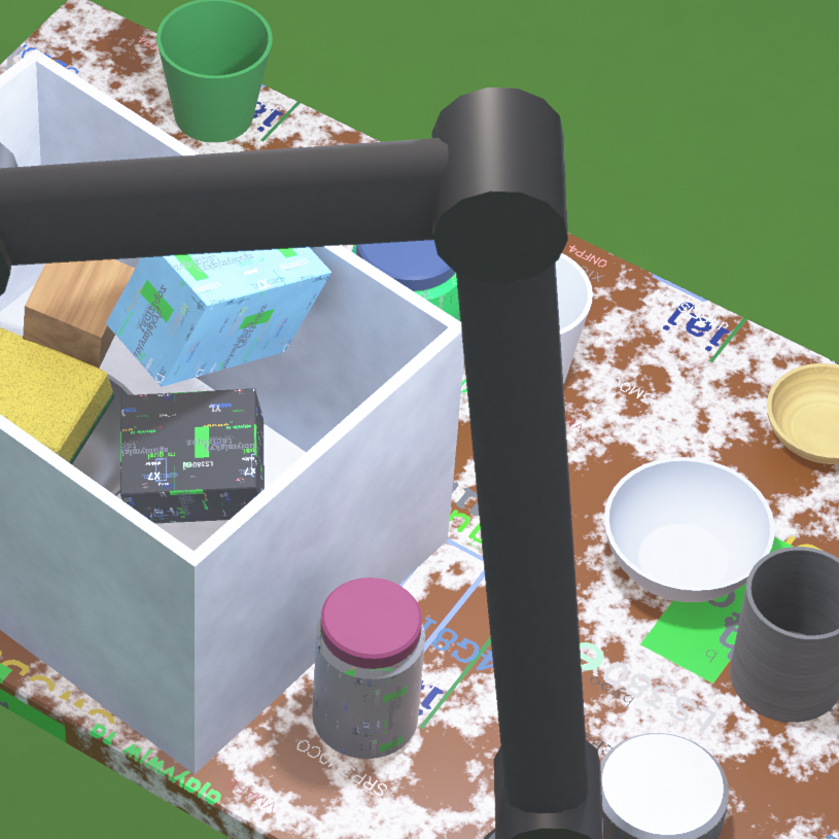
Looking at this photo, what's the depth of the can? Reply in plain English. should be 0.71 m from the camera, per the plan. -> I'd estimate 2.24 m.
